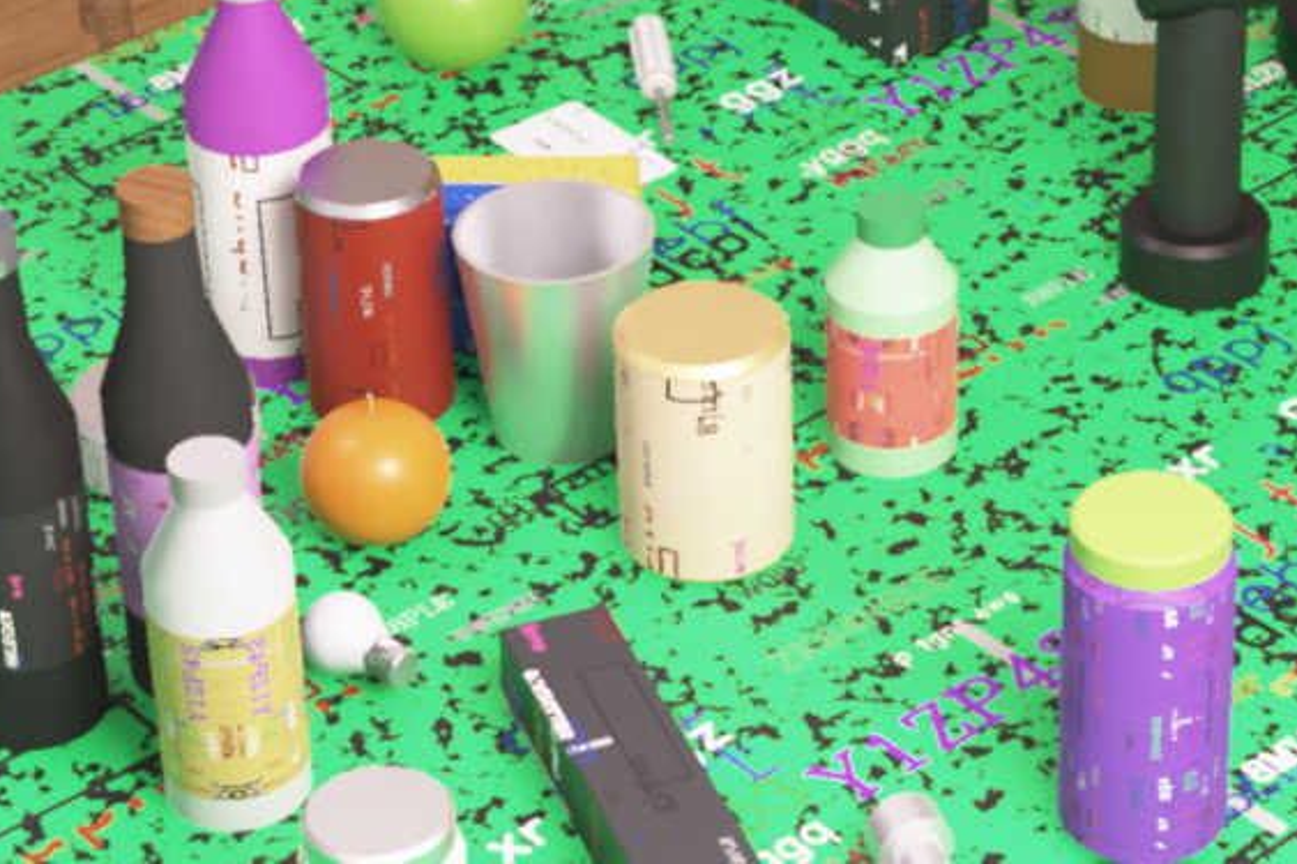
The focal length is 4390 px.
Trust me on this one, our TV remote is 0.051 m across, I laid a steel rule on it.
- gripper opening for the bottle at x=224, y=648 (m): 0.06
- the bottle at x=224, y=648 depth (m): 1.68
